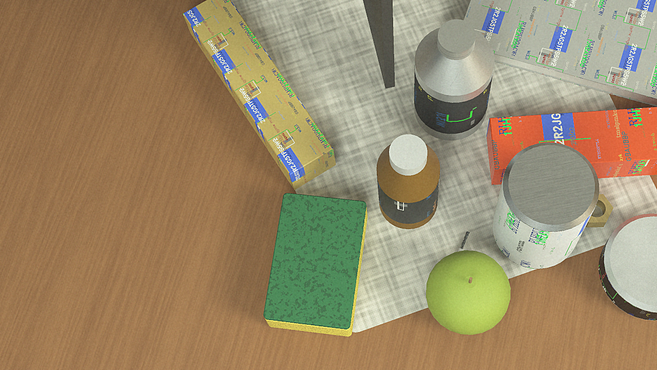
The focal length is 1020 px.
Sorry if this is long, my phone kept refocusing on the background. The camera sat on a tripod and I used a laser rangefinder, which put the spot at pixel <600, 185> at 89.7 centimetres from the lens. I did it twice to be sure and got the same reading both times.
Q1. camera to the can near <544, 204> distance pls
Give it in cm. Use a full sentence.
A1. Seen from the camera, the can near <544, 204> lies at a depth of 77.9 centimetres.

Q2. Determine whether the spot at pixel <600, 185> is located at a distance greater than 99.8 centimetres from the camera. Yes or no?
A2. No

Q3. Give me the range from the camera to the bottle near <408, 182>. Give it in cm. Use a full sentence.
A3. The camera depth at the bottle near <408, 182> is 81.1 centimetres.

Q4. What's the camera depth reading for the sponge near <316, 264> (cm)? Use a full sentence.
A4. In camera coordinates, the sponge near <316, 264> has a depth of 85.5 centimetres.

